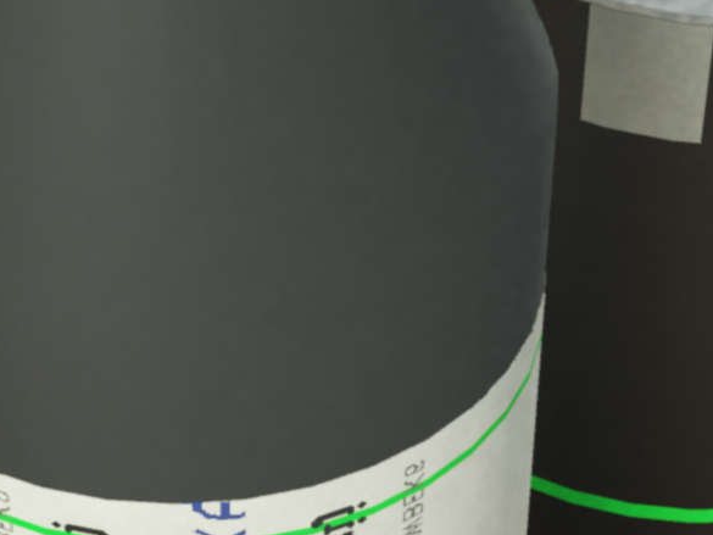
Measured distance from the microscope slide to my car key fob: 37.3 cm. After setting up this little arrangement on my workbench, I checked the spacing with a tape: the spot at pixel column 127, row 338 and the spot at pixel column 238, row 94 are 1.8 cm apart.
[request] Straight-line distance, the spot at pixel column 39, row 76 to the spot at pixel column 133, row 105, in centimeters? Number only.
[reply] 0.6
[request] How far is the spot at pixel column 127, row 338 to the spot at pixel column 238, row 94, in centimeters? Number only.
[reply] 1.8
